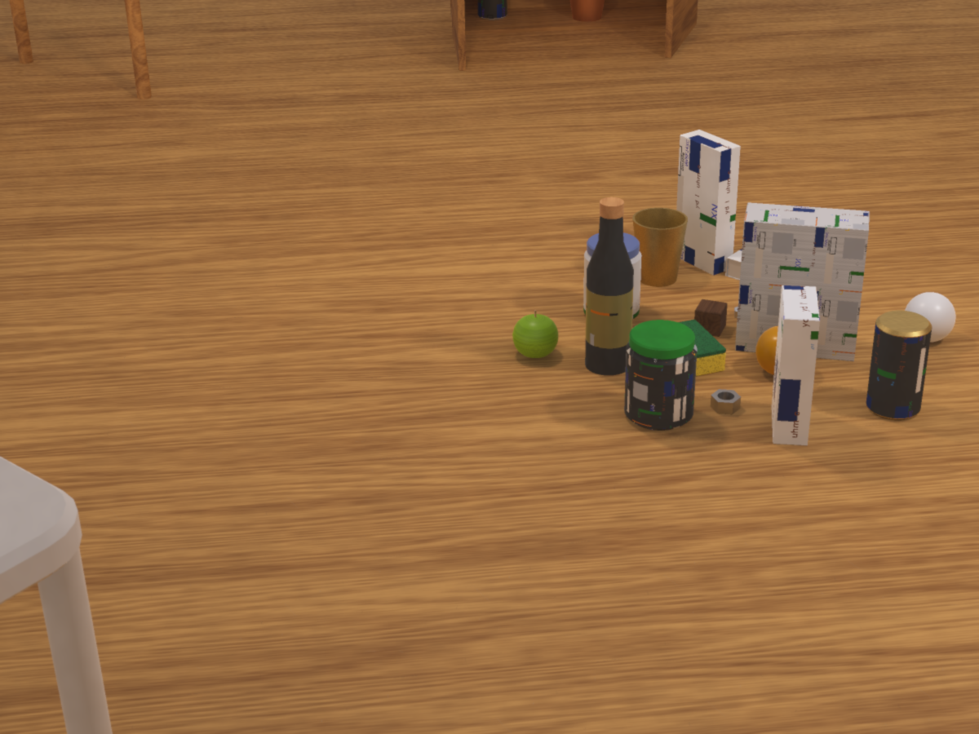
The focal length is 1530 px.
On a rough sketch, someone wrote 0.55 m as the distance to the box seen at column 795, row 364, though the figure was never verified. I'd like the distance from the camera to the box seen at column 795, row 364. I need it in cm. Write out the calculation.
Physical size ≈ 18.9 cm
Edge pixels: (788, 443), (802, 286)
Size in pixels = sqrt((802 - 788)^2 + (443 - 286)^2) = 158 px
Distance from the camera = focal length * physical size / size in pixels = 1530 * 18.9 / 158 = 183.0 cm
